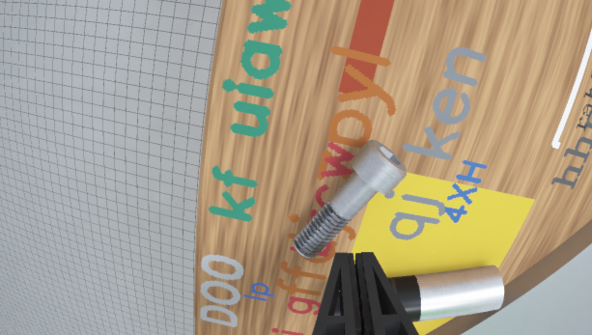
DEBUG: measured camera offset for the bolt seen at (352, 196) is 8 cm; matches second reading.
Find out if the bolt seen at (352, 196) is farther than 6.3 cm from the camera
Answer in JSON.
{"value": true}
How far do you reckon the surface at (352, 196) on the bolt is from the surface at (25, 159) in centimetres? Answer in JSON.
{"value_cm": 81.8}
